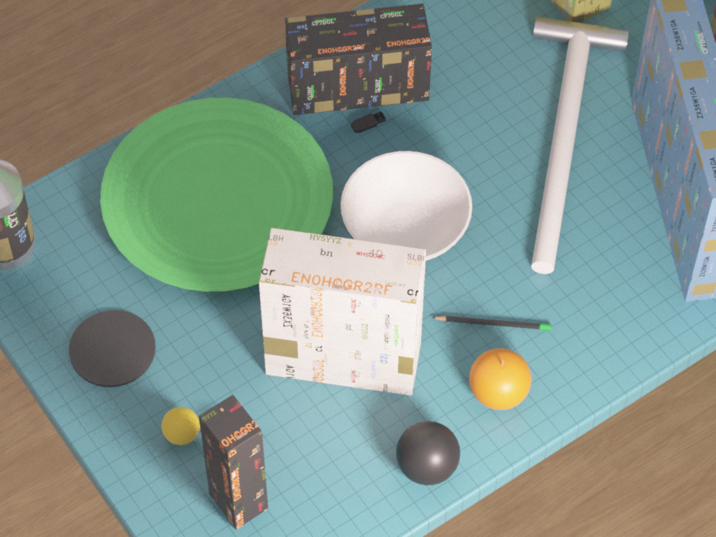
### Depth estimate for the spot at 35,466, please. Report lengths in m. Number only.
3.25

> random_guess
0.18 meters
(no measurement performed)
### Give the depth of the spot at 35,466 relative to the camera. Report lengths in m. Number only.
3.25

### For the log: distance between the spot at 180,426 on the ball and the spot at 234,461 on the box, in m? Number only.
0.16

